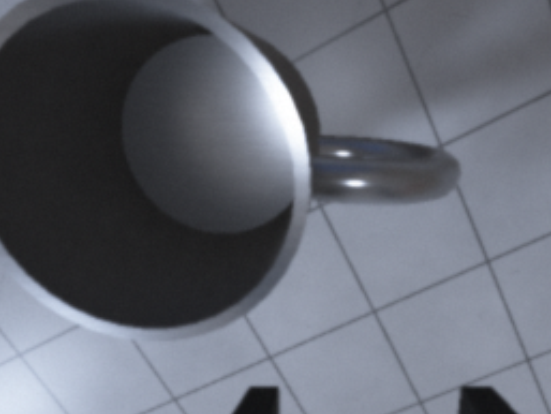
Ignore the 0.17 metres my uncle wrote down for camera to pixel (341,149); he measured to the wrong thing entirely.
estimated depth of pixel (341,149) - 0.158 metres
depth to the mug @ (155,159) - 0.186 metres
